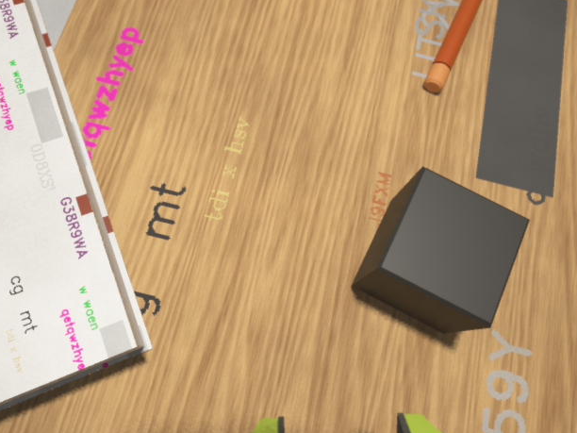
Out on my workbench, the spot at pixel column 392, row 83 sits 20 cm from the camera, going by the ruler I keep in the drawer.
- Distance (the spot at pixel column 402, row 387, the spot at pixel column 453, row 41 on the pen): 14 cm
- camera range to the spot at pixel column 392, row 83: 20 cm
